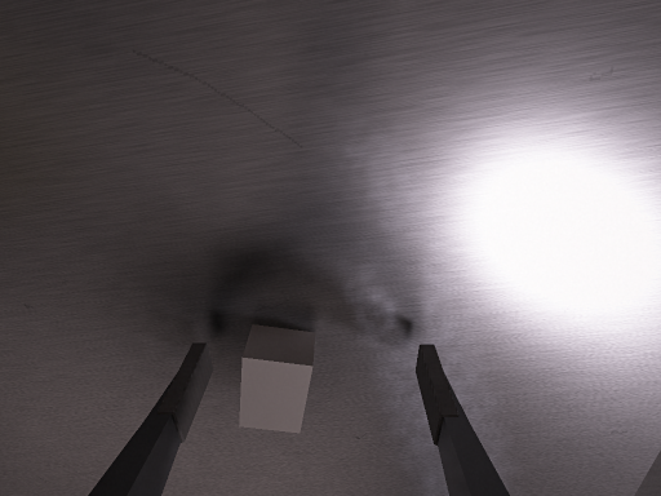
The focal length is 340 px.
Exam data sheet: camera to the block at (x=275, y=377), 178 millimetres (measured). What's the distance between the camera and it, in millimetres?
178 millimetres.
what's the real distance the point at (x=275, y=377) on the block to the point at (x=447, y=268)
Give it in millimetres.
Approximately 105 millimetres.
